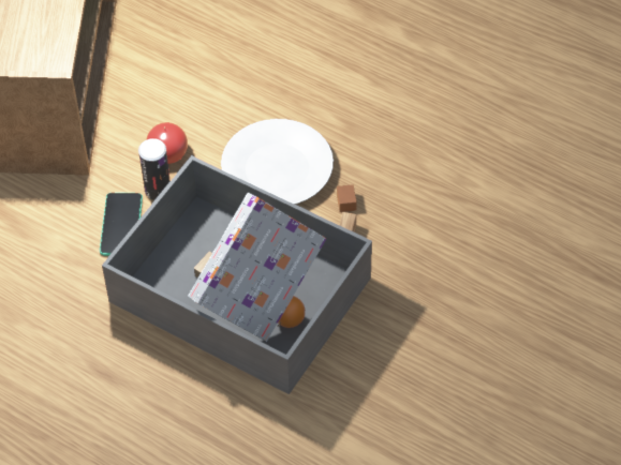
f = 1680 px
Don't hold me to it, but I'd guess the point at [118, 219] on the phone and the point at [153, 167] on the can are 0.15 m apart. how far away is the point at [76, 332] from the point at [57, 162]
about 0.38 m
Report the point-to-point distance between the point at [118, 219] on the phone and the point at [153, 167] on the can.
about 0.13 m
